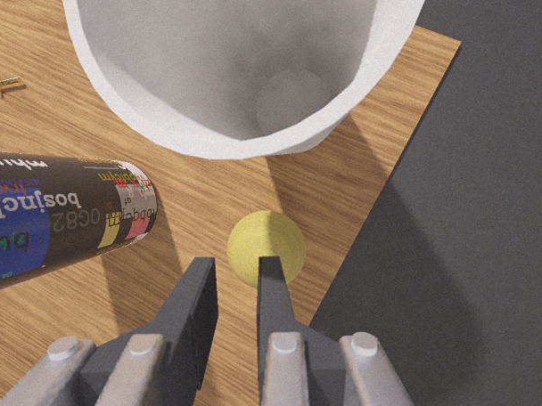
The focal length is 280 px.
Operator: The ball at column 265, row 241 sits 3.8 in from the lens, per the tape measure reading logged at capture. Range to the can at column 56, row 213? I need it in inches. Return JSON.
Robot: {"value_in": 3.2}
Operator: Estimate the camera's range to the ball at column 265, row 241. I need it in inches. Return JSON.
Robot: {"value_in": 3.8}
